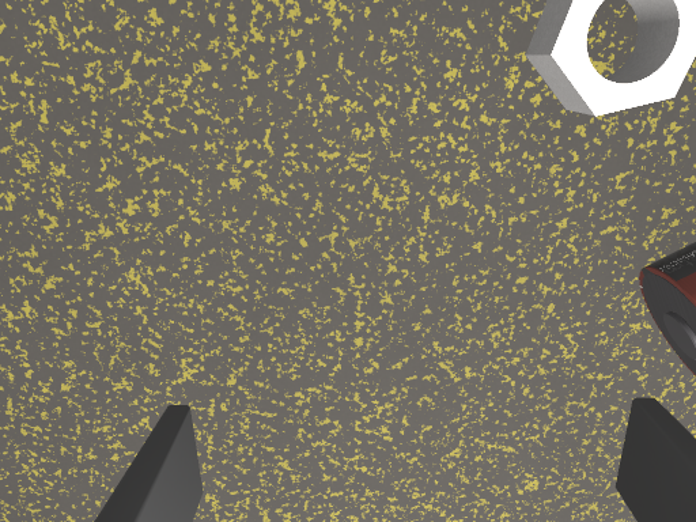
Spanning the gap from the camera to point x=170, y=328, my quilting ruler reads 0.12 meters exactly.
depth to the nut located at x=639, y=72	0.094 meters
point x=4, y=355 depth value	0.121 meters
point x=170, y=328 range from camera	0.12 meters
